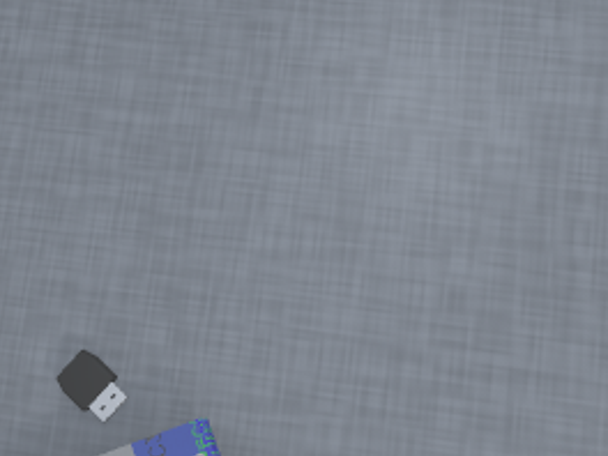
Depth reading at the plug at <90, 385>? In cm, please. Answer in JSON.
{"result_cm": 42.2}

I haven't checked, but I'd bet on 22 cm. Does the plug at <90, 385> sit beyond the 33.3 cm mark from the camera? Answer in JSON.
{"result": true}

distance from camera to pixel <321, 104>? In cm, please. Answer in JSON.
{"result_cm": 44.9}

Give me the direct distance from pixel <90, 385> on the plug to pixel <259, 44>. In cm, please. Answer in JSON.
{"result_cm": 16.2}

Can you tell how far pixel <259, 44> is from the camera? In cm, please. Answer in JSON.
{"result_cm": 45.5}

